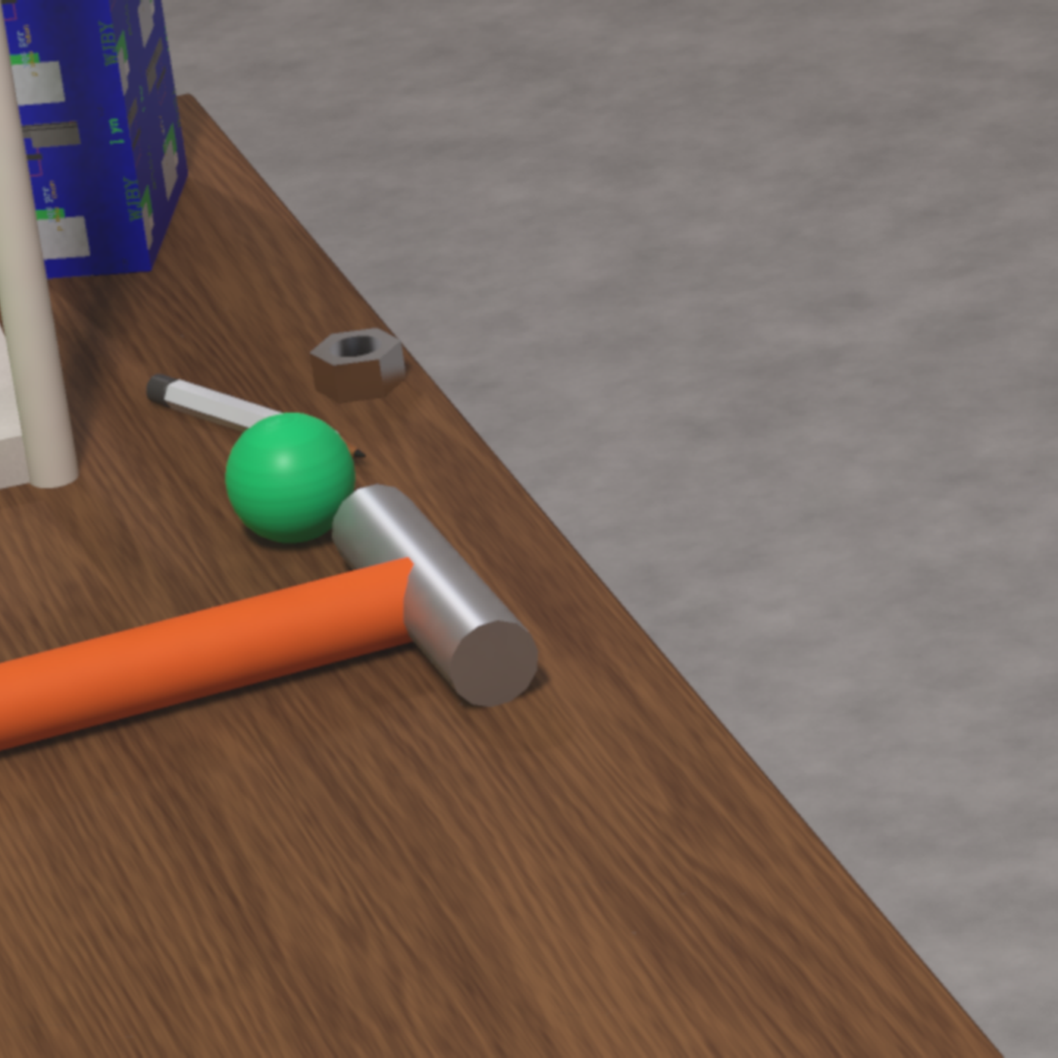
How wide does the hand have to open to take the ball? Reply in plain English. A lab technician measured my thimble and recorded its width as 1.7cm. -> Measured across, the ball comes to 4cm.
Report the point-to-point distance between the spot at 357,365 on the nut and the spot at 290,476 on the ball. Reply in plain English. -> Between the spot at 357,365 on the nut and the spot at 290,476 on the ball, the distance is 12cm.
